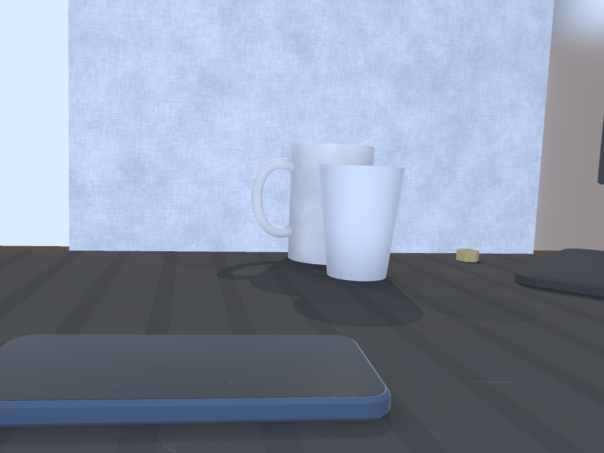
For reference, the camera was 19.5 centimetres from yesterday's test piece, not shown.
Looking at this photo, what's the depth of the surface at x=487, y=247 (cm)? The surface at x=487, y=247 sits about 96.7 centimetres away.
